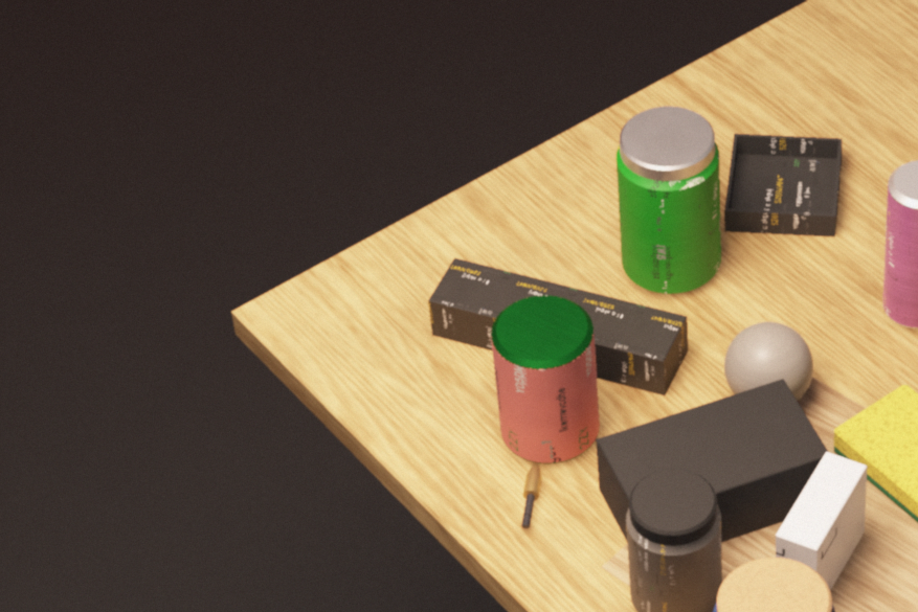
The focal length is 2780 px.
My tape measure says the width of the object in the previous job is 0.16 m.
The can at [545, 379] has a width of 0.07 m.
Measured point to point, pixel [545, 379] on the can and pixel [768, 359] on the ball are 0.17 m apart.
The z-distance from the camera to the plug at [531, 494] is 2.03 m.
